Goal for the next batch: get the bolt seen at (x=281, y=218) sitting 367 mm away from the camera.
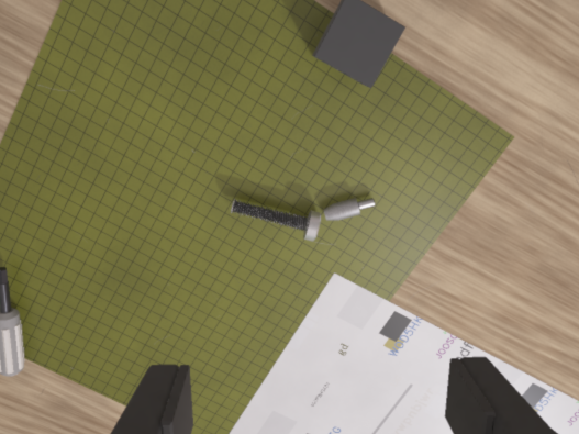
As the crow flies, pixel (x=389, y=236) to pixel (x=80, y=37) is 226 mm.
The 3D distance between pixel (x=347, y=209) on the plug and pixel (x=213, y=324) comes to 128 mm.
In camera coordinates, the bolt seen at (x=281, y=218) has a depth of 302 mm.
